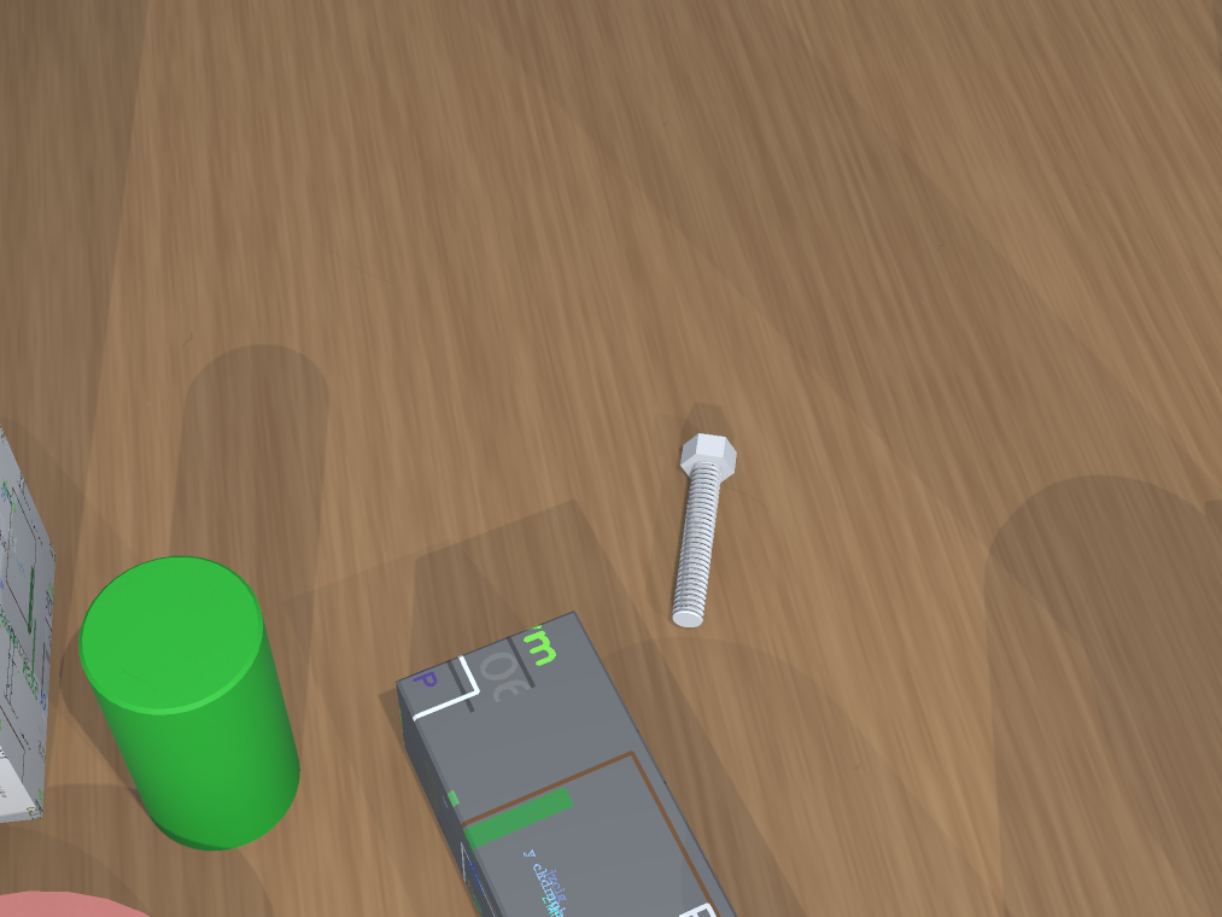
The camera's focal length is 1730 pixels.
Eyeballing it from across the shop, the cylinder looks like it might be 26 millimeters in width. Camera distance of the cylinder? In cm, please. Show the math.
Real size ~ 3.5 cm
Edges: (115, 738), (275, 667)
Size in the image = sqrt((275 - 115)**2 + (738 - 667)**2) = 175 px
Distance from the camera = focal length * real size / size in the image = 1730 * 3.5 / 175 = 34.6 cm
